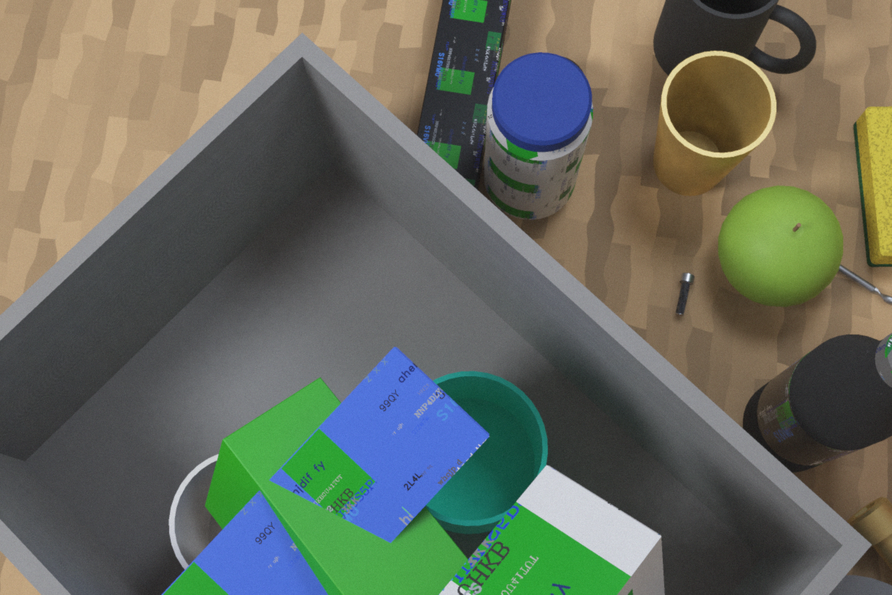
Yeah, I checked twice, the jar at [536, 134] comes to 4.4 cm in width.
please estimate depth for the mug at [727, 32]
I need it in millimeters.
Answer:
564 mm
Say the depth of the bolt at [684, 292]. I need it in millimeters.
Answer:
595 mm
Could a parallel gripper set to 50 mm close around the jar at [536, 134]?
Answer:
yes
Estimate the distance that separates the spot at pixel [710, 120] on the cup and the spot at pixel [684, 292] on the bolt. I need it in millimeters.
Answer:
86 mm
